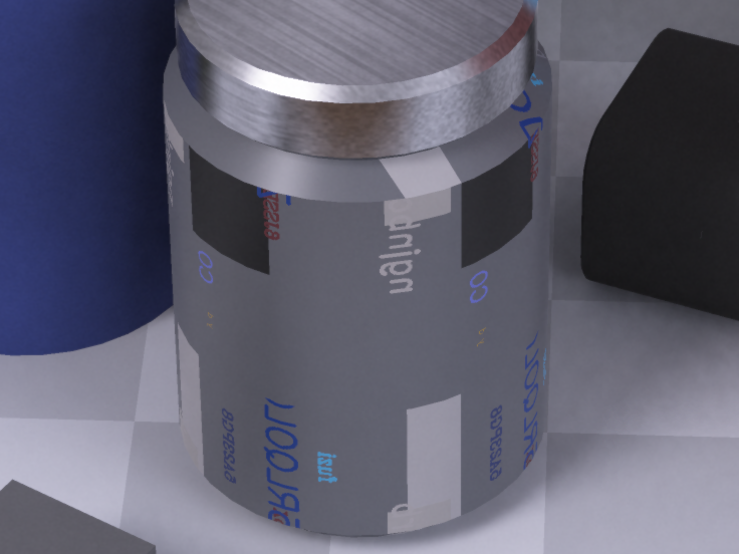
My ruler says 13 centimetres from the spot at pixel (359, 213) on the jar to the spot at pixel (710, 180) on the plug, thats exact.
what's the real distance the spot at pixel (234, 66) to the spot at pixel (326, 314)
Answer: Approx. 6.2 centimetres
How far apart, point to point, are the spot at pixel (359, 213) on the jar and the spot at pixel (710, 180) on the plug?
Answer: 13 centimetres
